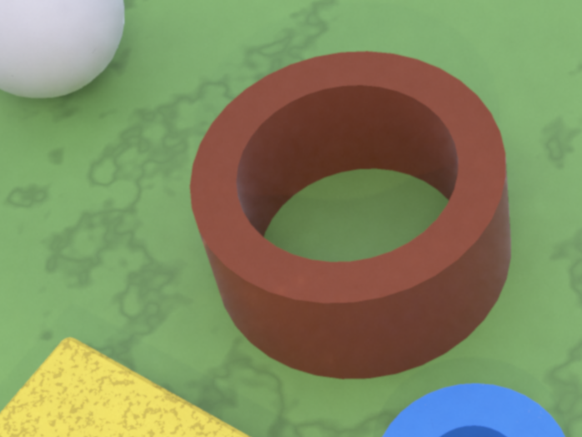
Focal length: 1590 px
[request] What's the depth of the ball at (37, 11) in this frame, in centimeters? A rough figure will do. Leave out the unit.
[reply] 60
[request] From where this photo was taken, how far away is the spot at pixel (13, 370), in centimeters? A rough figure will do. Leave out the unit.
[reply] 57
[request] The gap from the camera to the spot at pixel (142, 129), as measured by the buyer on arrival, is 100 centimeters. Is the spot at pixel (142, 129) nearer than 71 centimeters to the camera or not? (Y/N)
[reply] N
